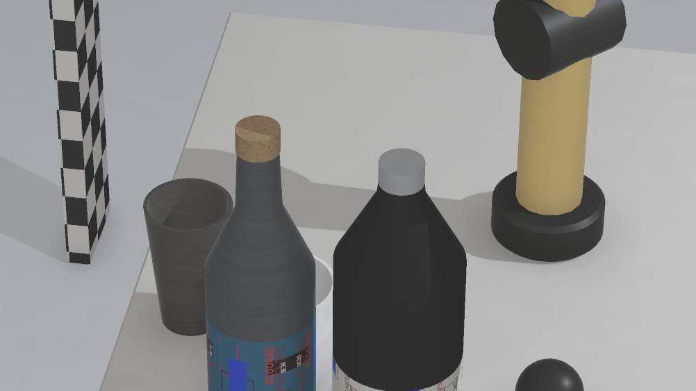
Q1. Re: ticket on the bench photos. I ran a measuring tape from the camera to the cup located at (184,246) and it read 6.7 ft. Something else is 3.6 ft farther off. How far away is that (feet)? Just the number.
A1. 10.3

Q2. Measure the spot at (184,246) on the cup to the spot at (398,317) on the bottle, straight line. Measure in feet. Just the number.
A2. 1

